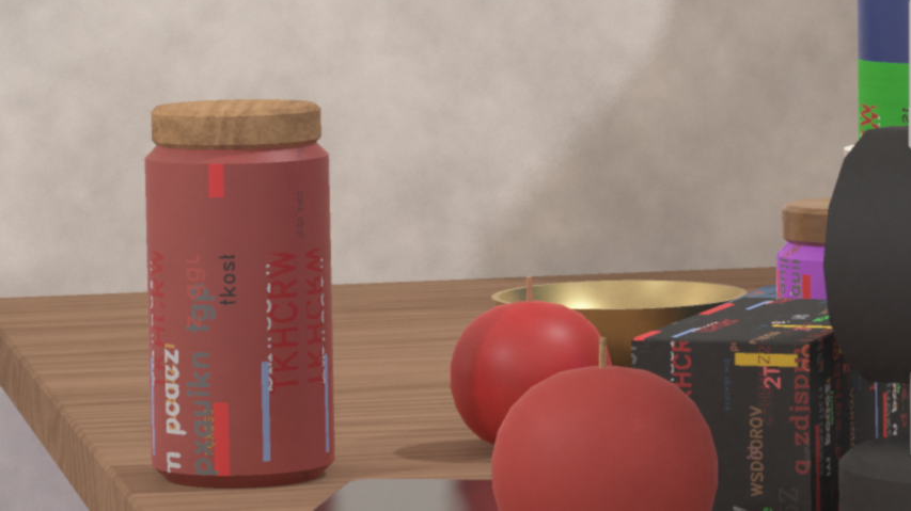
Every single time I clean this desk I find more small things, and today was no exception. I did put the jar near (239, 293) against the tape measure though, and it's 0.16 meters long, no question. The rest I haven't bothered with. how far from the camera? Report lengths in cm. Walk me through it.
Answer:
Physical size ≈ 16.0 cm, as given
Endpoints: (235, 99), (244, 487)
Size in the image = √((244 − 235)² + (487 − 99)²) = 388 px
Focal length ≈ 4780 px
Depth = focal length × physical size / size in the image = 4780 × 16.0 / 388 = 197.1 cm
